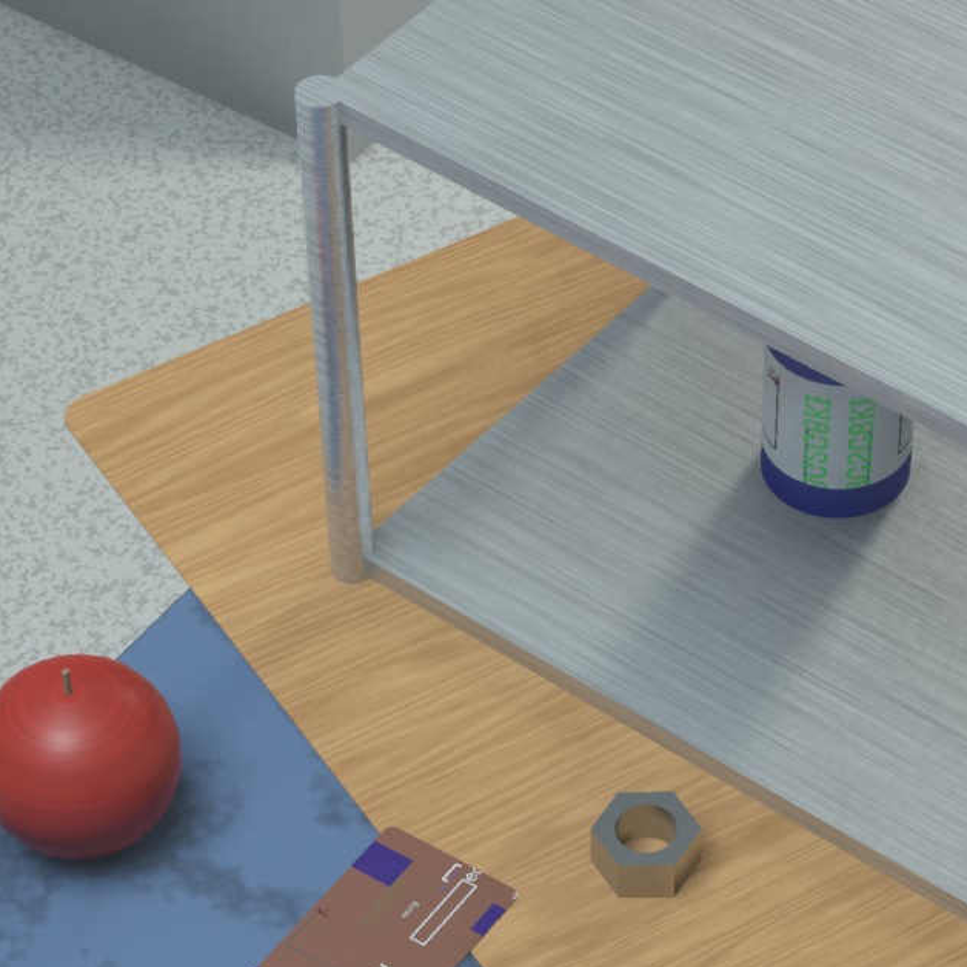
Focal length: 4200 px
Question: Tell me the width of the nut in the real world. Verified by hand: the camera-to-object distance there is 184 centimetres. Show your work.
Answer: Depth = 184.0 cm, as given
Endpoints: (592, 844), (701, 844)
Size in the image = 701 - 592 = 109 px
Physical size = depth × size in the image / focal length = 184.0 × 109 / 4200 = 4.8 cm
